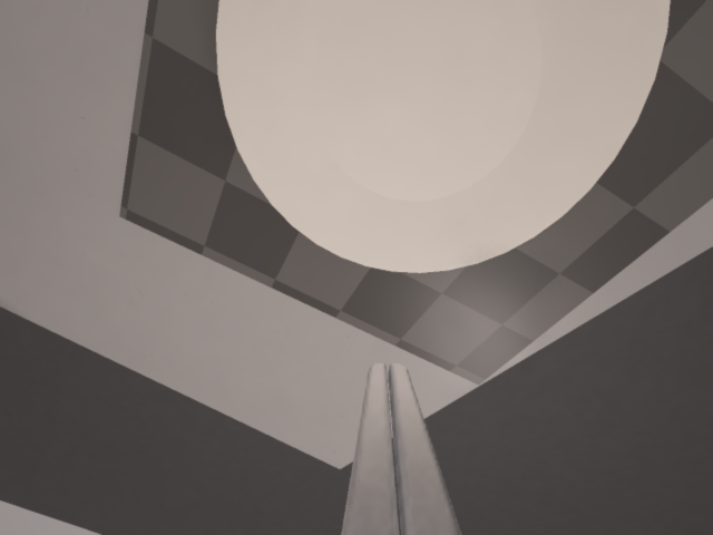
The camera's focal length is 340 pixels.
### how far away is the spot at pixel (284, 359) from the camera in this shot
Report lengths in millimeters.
Approximately 319 millimeters

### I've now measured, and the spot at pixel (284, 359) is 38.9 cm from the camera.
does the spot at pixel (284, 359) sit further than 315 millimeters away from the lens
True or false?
True

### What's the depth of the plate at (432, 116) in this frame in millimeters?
Approximately 229 millimeters

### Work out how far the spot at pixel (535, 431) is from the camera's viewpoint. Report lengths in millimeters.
Approximately 2013 millimeters

